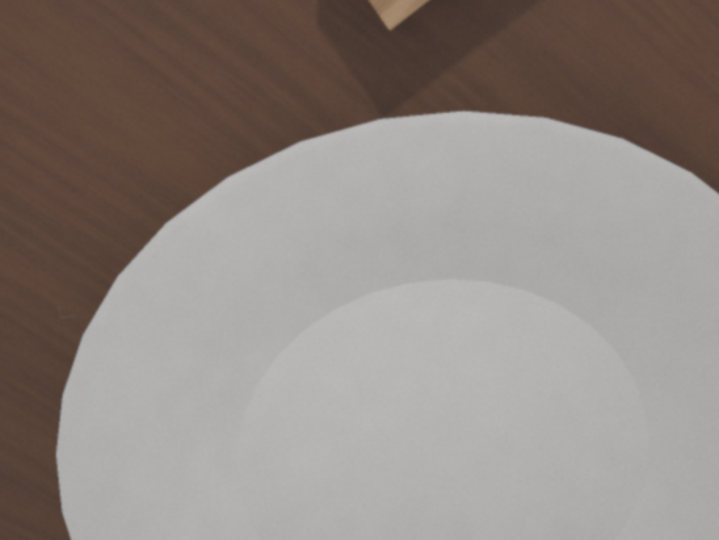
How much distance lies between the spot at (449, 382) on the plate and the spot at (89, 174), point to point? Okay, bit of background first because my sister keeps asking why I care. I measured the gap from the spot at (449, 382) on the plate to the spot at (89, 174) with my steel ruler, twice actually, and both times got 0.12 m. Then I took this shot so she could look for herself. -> That's given as 0.12 m.
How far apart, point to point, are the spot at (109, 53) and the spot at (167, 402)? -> I get 0.1 m.
